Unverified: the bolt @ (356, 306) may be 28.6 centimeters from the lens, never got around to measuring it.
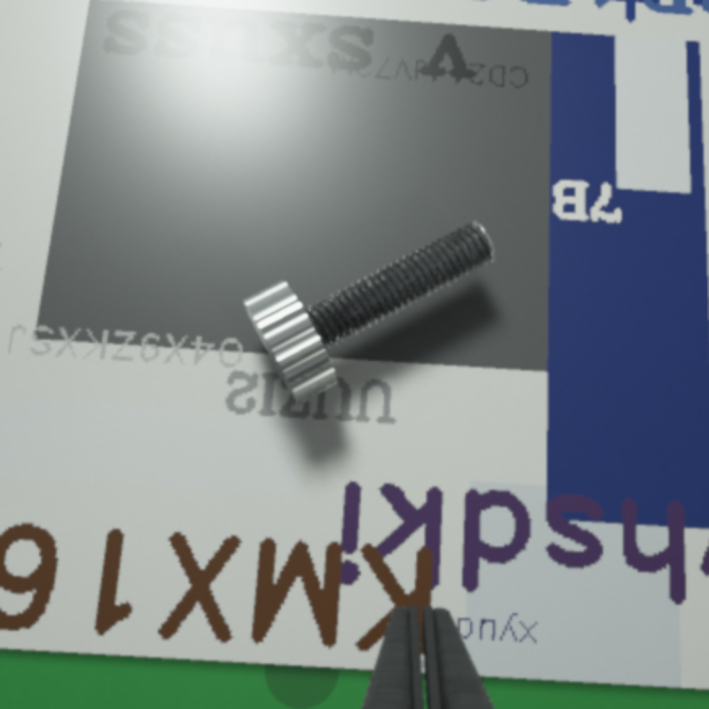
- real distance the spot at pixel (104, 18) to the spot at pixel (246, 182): 6.6 centimeters
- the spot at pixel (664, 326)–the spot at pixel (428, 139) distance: 8.3 centimeters
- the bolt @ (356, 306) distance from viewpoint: 21.8 centimeters
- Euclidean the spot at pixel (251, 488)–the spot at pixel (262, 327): 4.5 centimeters
